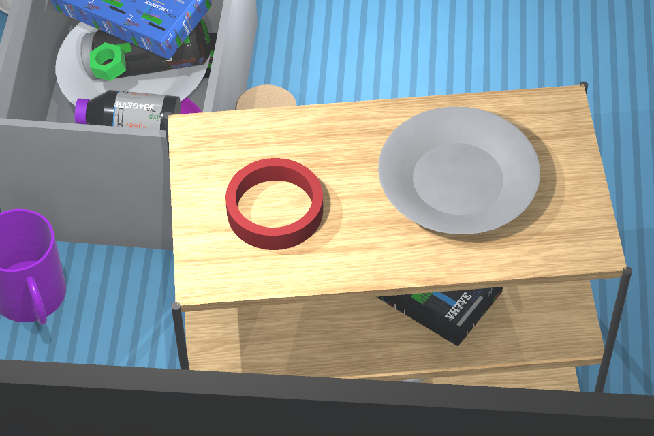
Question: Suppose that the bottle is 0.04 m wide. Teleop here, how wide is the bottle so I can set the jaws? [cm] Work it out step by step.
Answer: Physical size ≈ 4.0 cm (your figure)
Answer: 4.0 cm
